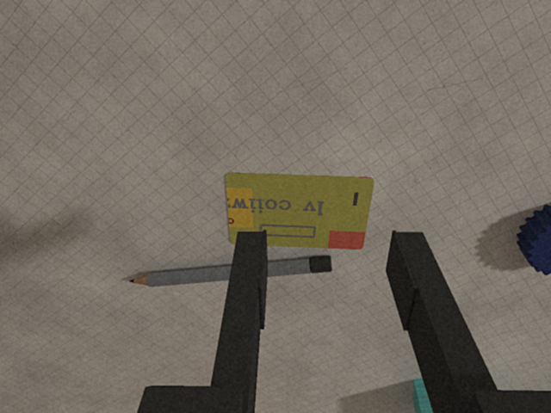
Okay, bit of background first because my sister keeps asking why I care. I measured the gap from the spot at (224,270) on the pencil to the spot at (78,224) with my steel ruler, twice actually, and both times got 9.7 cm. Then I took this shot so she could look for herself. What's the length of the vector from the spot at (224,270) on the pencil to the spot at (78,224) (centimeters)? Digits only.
9.7
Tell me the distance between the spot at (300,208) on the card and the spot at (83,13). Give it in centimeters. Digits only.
14.7
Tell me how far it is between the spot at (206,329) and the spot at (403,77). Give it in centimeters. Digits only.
22.7
